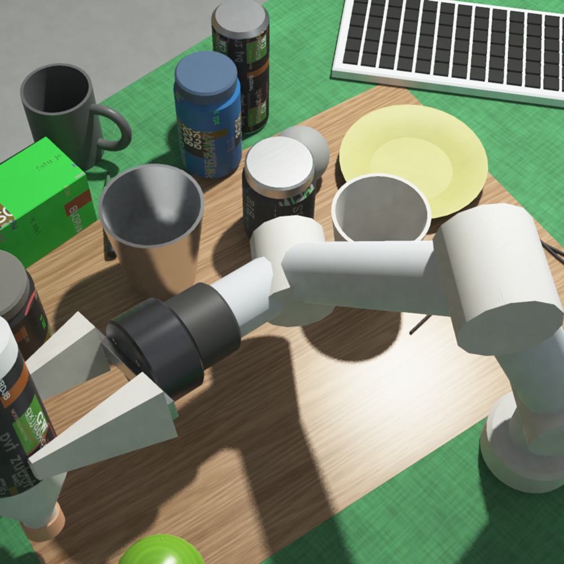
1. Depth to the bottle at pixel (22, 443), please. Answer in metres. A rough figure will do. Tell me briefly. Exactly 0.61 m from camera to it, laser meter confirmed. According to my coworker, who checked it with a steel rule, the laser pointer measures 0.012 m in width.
0.61 m, going by the figure you gave.
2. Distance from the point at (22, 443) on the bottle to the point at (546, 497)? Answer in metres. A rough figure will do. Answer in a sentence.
It comes to 0.41 m.
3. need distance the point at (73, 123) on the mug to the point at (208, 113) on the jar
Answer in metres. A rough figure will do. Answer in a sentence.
I get 0.13 m.
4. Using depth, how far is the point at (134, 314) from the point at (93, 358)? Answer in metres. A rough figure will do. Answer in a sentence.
I get 0.06 m.
